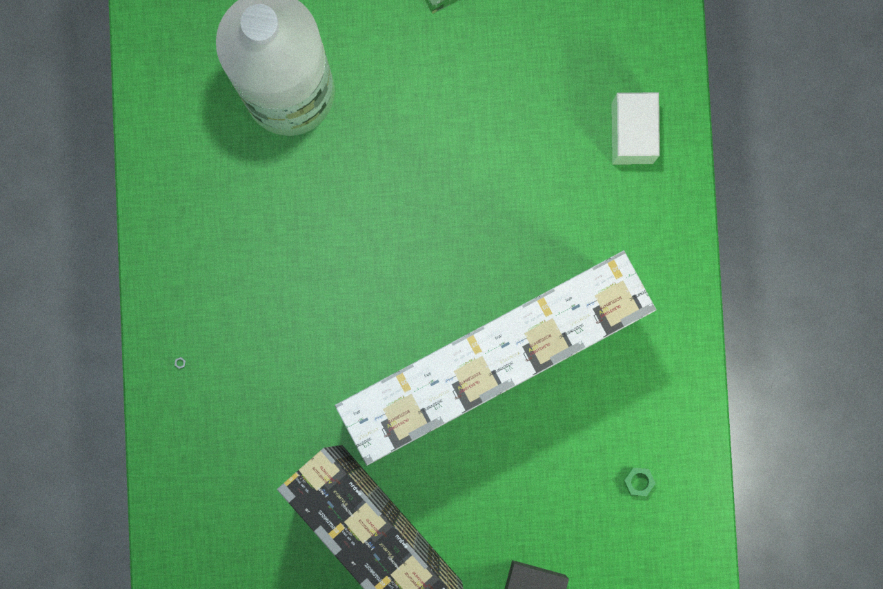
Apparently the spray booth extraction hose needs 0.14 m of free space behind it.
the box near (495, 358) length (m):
0.3
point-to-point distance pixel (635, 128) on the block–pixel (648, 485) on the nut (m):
0.3
